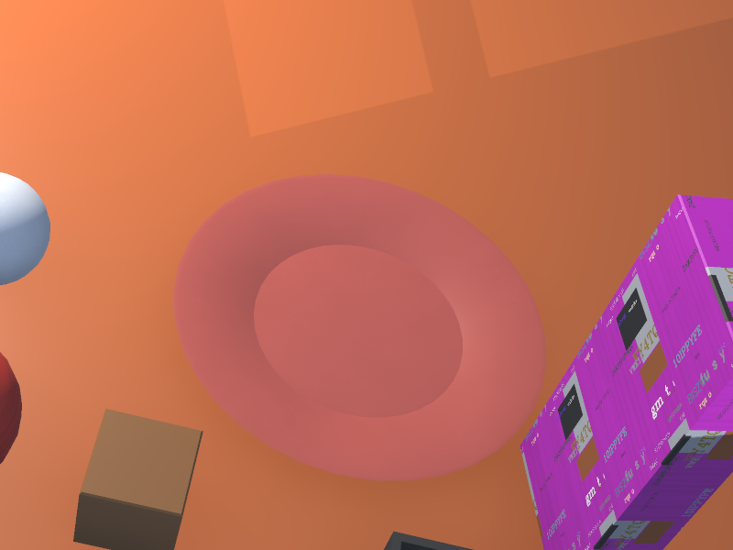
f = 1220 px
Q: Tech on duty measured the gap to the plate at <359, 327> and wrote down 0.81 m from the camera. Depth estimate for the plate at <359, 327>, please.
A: You said it's 0.81 m.
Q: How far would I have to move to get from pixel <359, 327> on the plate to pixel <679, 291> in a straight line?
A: It comes to 0.26 m.
